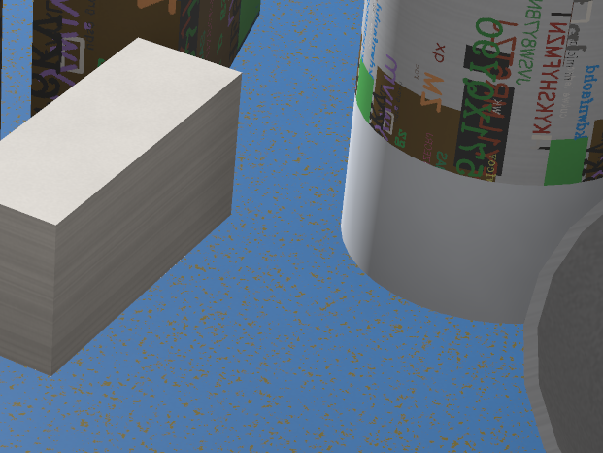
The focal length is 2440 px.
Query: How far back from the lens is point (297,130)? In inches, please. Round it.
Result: 26
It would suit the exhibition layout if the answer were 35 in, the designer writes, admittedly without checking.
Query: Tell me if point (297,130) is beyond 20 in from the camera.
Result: Yes.
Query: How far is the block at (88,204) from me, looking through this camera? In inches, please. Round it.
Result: 22
